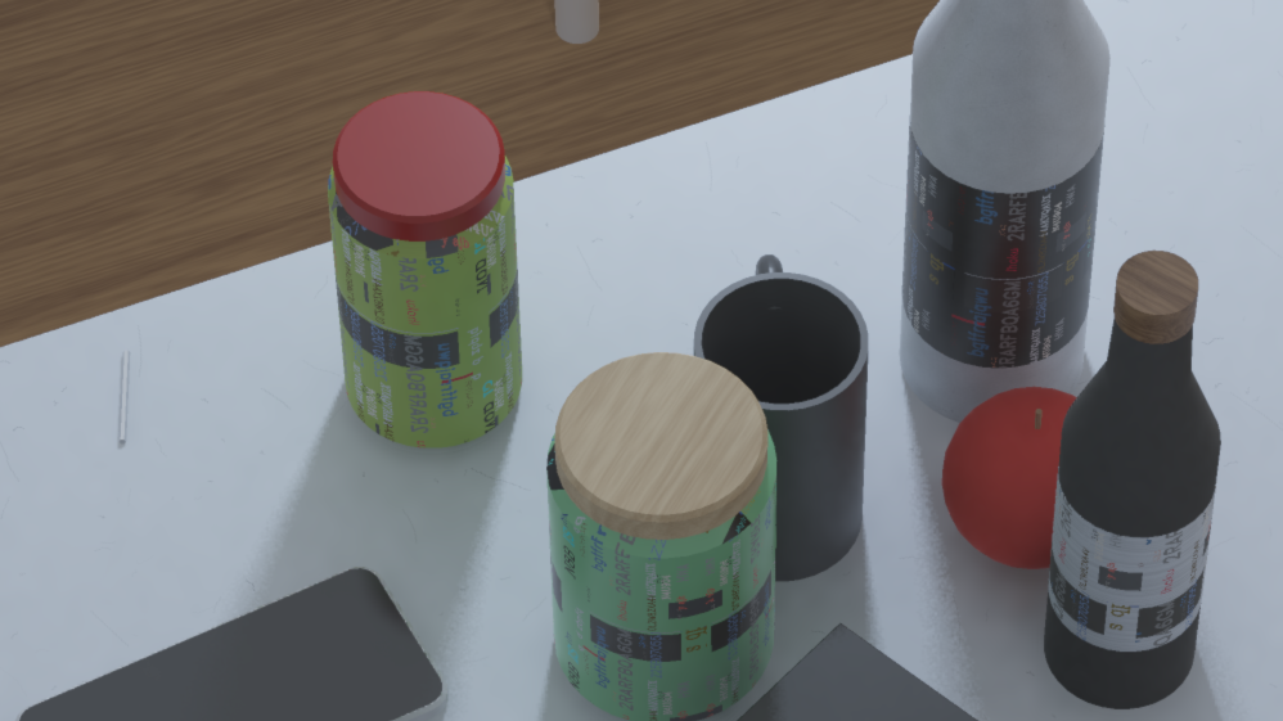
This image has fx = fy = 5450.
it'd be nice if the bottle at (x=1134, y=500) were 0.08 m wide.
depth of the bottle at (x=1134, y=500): 2.03 m
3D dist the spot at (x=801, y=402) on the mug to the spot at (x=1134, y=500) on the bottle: 0.14 m
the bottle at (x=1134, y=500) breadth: 0.06 m
